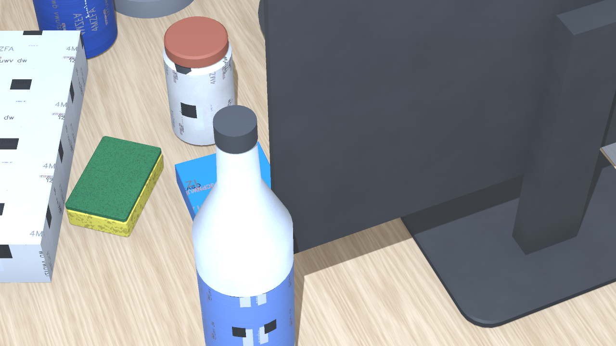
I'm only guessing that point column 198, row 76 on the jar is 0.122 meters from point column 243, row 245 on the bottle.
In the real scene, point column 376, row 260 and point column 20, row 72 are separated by 0.405 meters, point to point.
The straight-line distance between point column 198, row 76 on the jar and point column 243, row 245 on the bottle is 0.307 meters.
